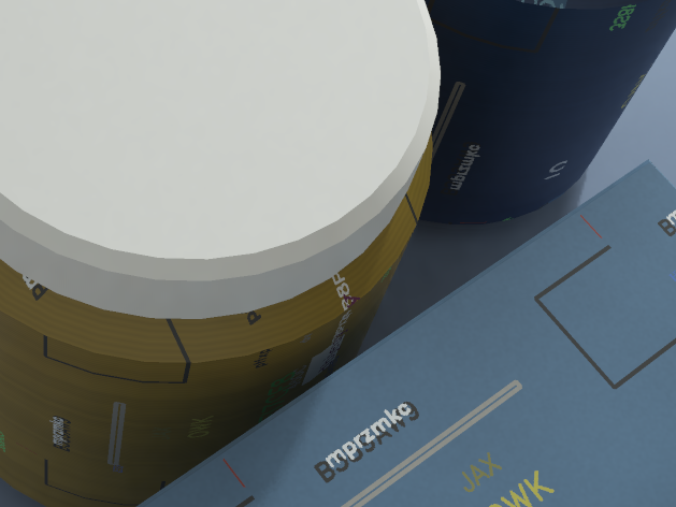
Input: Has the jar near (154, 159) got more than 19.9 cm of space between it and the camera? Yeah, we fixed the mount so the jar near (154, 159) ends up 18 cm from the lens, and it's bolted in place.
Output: no
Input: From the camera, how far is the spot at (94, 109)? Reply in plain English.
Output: In camera coordinates, the spot at (94, 109) has a depth of 18.2 cm.
